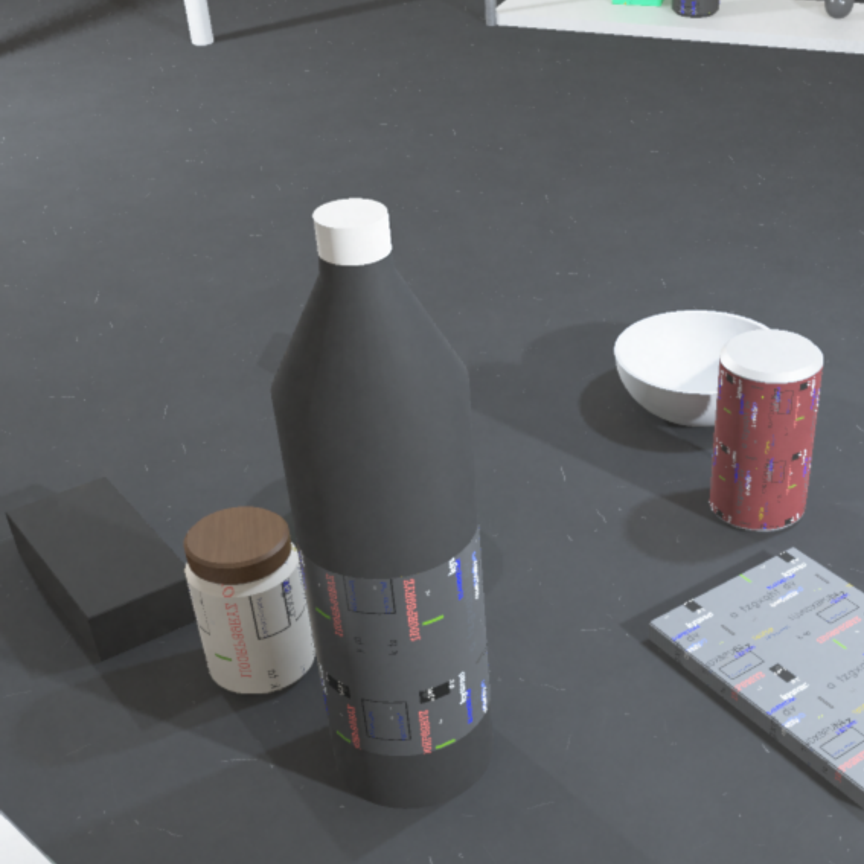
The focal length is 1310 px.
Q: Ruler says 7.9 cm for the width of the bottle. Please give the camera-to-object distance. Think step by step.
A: Actual size = 7.9 cm (given)
Edge pixels: (291, 510), (475, 497)
Size in the image = √((475 - 291)² + (510 - 497)²) = 184 px
Distance from the camera = focal length × actual size / size in the image = 1310 × 7.9 / 184 = 56.2 cm
